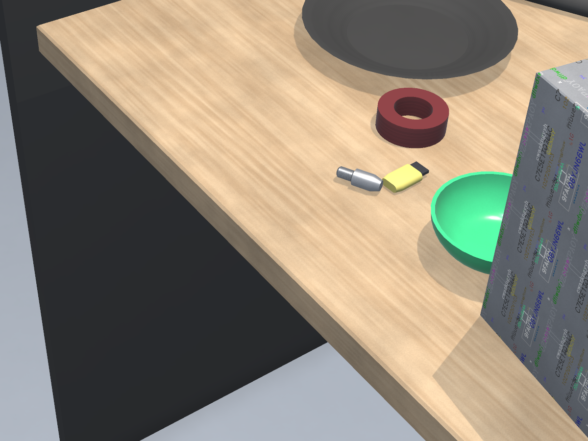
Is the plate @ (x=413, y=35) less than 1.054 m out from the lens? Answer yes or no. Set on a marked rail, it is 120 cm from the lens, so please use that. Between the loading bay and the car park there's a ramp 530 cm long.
No.
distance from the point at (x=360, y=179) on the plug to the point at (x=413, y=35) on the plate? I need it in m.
0.277
